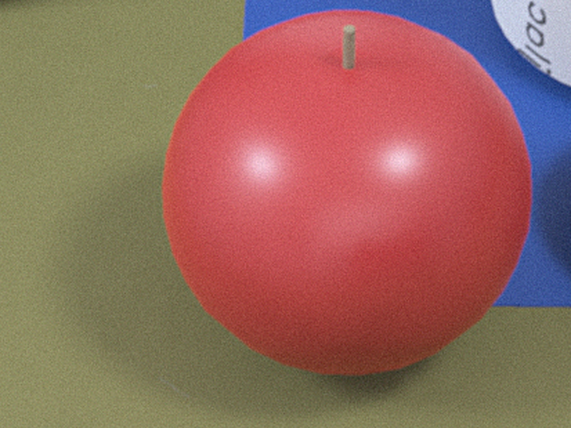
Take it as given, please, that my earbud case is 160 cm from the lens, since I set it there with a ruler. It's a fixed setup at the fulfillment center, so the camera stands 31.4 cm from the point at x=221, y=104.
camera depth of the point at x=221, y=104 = 31.4 cm
